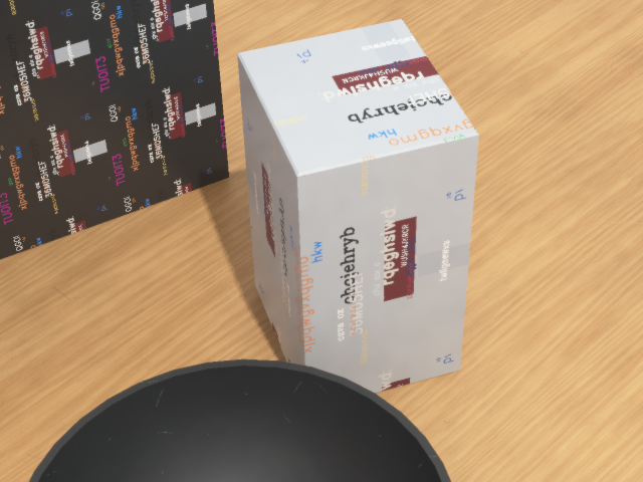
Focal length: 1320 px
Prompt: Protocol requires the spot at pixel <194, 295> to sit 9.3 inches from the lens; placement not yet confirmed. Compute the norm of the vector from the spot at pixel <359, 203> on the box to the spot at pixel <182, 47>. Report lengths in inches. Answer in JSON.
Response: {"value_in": 5.8}

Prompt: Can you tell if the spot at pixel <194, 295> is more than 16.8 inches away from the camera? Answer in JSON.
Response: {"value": true}

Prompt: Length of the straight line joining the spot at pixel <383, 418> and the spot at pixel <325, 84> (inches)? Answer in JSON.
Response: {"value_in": 4.7}

